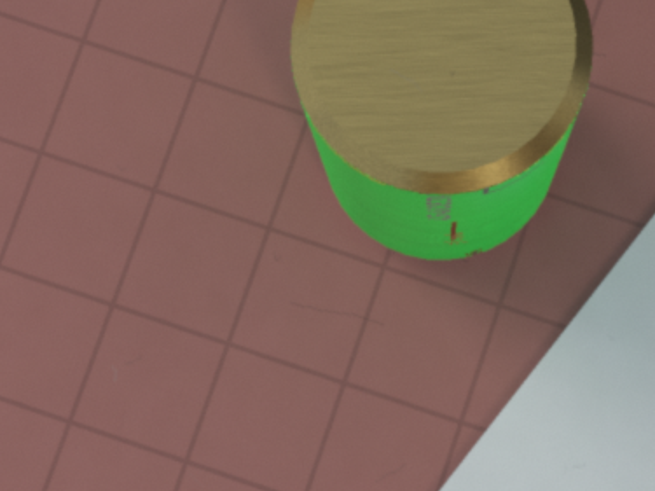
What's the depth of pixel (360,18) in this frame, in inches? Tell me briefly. The camera is separated from pixel (360,18) by 14.7 inches.
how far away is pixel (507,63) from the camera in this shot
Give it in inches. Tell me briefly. Pixel (507,63) sits 14.5 inches from the camera.
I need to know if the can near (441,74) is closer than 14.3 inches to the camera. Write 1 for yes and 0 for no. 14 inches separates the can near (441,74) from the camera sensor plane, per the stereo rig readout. 1.
